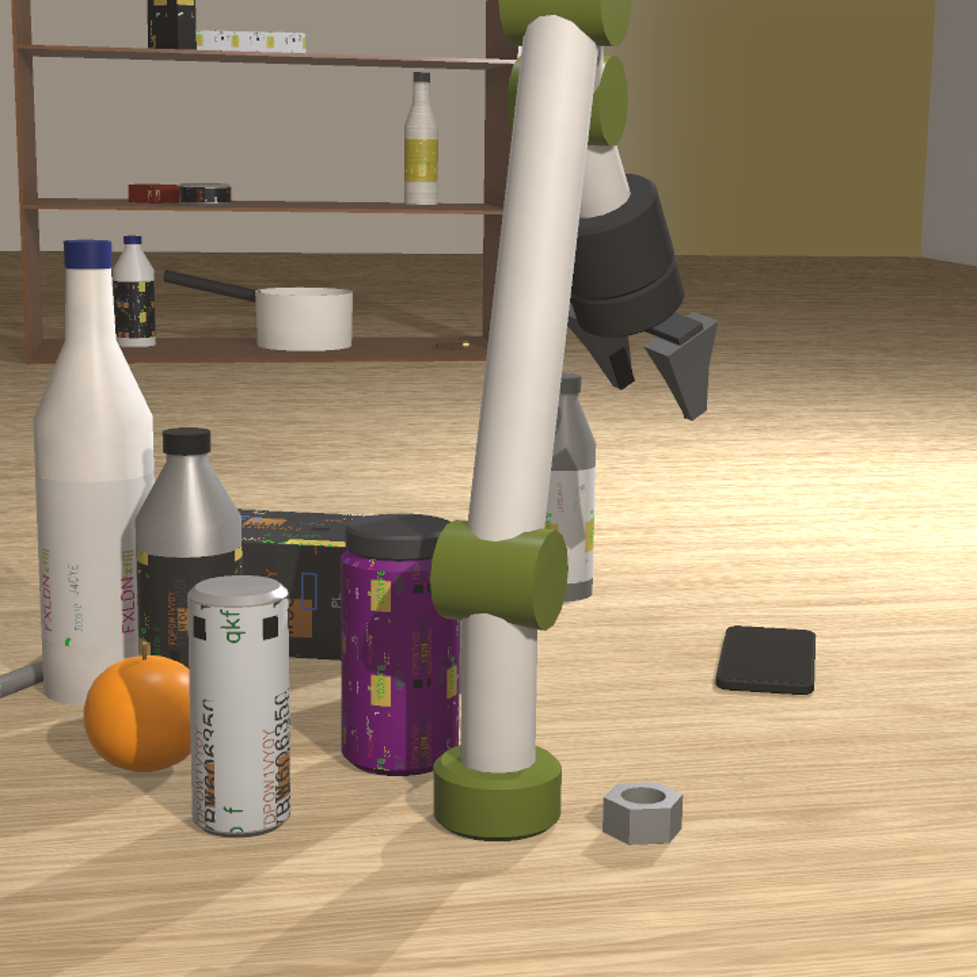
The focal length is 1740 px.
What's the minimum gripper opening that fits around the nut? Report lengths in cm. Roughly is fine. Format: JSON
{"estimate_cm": 4}
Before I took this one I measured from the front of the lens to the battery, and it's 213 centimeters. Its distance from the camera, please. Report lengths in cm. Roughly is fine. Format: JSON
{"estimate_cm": 213}
